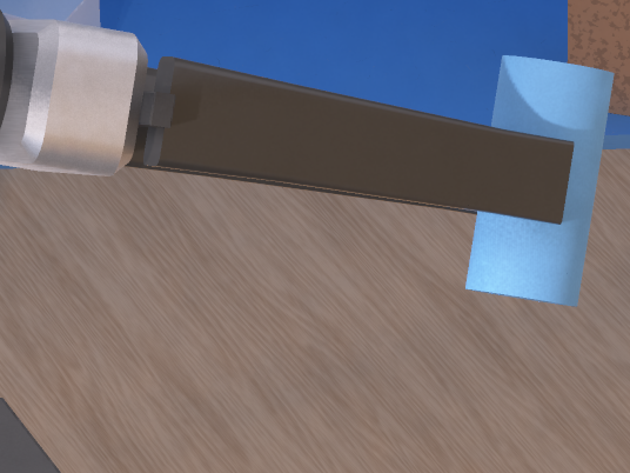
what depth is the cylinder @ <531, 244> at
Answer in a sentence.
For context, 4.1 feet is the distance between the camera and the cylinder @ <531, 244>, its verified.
That's given as 4.1 feet.
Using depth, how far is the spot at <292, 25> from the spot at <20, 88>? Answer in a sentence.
It comes to 4.8 feet.
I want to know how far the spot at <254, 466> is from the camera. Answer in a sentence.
The camera is 7.9 feet from the spot at <254, 466>.
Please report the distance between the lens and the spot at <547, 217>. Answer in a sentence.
It's 4.1 feet away.
